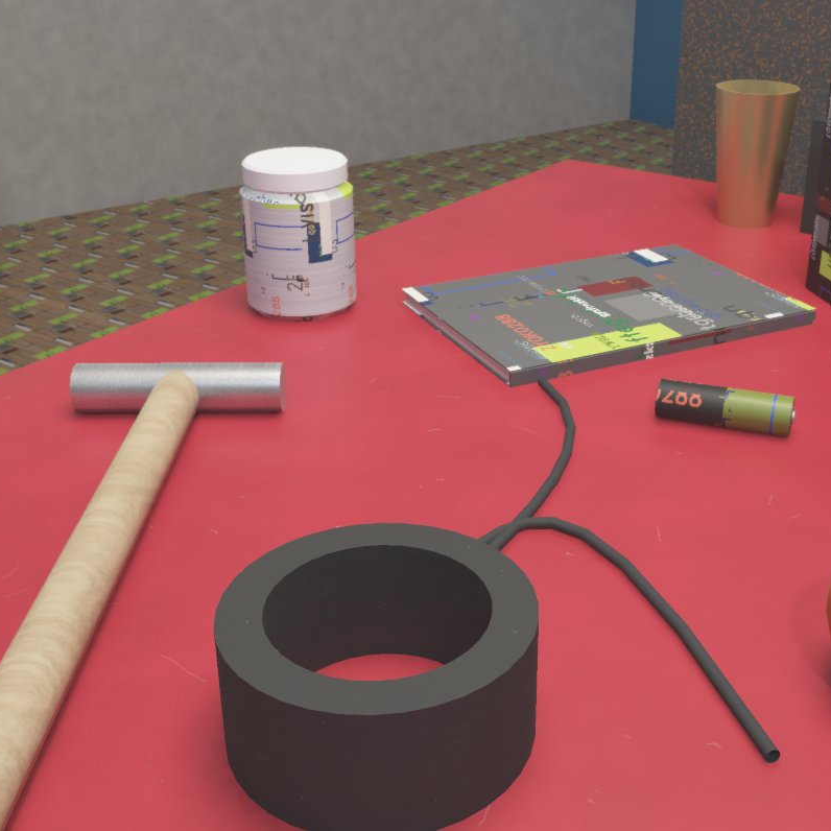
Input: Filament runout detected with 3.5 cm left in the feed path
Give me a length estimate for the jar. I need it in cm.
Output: 11.2 cm.
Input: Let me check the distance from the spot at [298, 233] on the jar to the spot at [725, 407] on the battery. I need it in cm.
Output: 28.8 cm.
